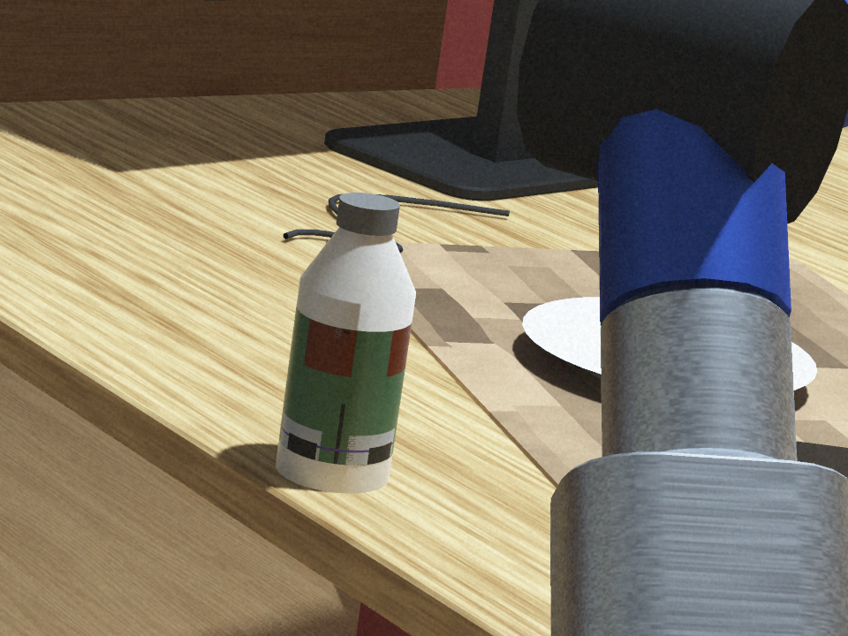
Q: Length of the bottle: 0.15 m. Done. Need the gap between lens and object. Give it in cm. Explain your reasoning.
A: Real size ≈ 15.0 cm, as given
Edge pixels: (329, 491), (370, 194)
Size in pixels = √((370 − 329)² + (491 − 194)²) = 300 px
Focal length ≈ 2590 px
Distance = focal length × real size ÷ size in pixels = 2590 × 15.0 ÷ 300 = 129.5 cm
